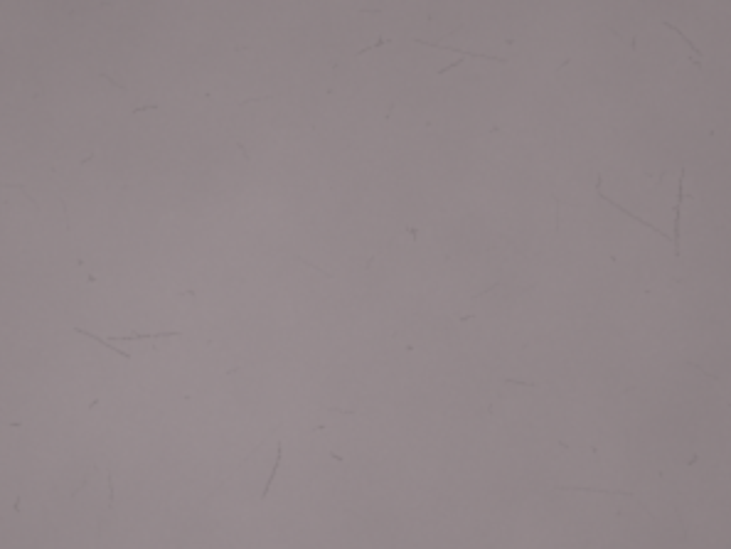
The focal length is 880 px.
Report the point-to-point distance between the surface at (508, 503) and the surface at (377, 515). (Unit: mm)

28

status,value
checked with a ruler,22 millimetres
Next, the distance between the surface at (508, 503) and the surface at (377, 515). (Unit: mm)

22

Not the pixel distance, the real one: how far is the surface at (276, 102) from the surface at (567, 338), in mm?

69

